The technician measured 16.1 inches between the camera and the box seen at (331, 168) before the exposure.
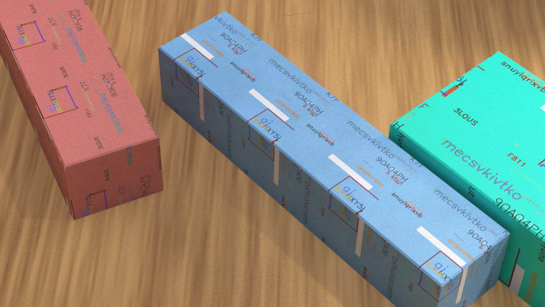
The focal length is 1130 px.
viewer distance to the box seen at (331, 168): 16.1 inches
